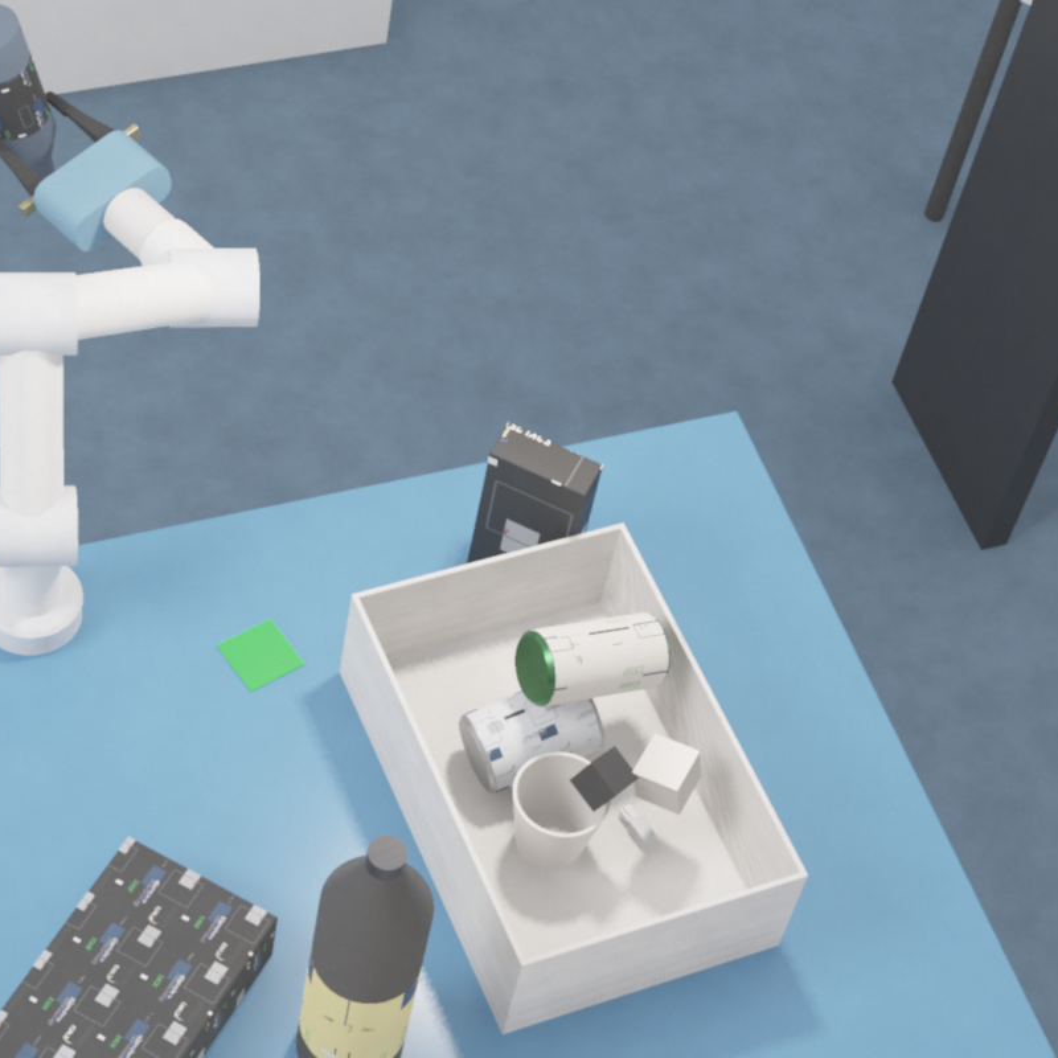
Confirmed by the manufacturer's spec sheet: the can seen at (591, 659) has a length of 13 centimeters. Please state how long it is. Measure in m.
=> 0.13 m
